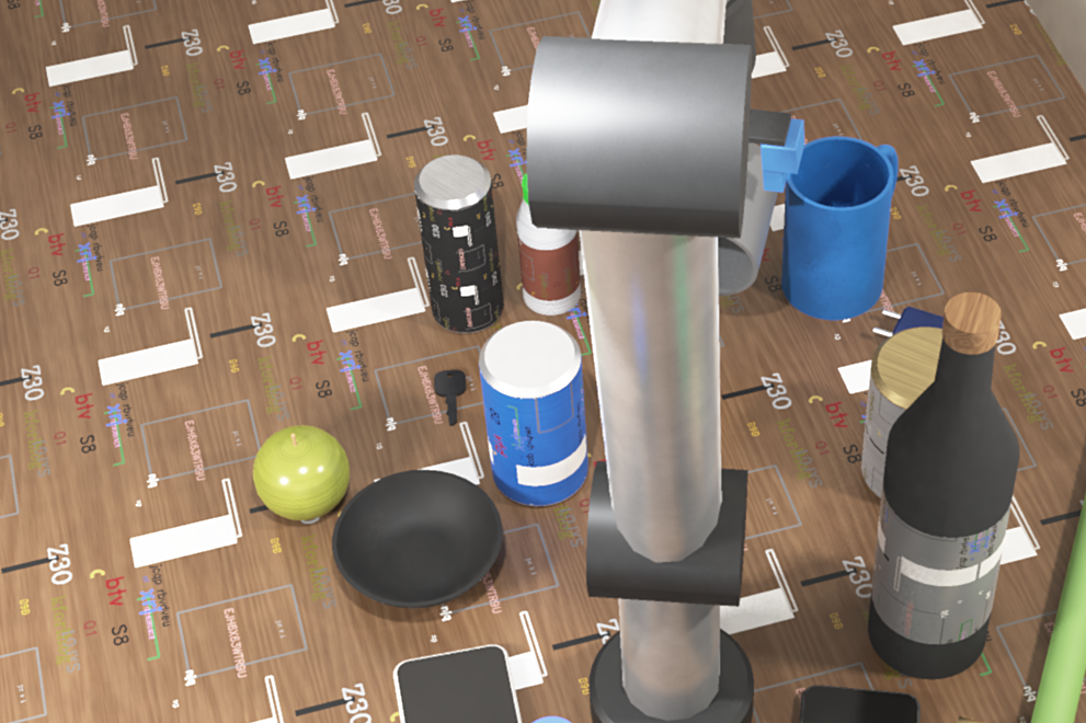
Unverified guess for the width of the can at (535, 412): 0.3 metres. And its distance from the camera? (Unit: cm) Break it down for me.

Actual size ≈ 6.3 cm
Endpoints: (486, 416), (583, 410)
Apparent size = √((583 − 486)² + (416 − 410)²) = 97 px
Focal length ≈ 2140 px
Distance = focal length × actual size ÷ apparent size = 2140 × 6.3 ÷ 97 = 139.0 cm
